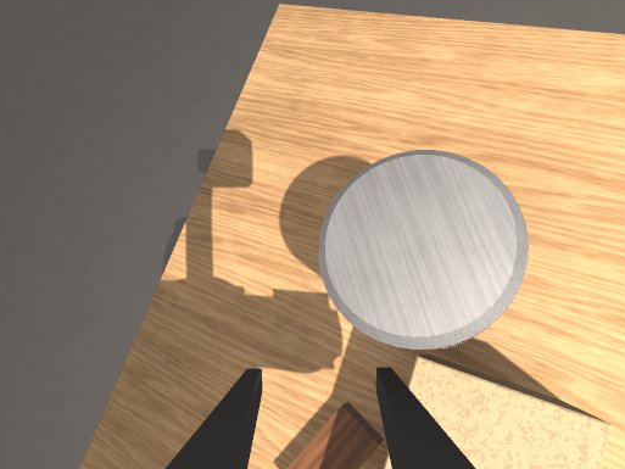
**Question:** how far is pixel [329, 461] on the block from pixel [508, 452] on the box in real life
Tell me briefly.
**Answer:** I'd say 107 millimetres.

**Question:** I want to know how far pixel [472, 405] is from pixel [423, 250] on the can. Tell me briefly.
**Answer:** 68 millimetres or so.

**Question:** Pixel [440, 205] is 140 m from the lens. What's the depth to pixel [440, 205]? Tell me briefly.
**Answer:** It looks closer to 138 millimetres, so I'd double-check that 140 m.

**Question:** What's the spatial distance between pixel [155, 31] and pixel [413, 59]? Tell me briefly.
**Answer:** approx 1773 millimetres

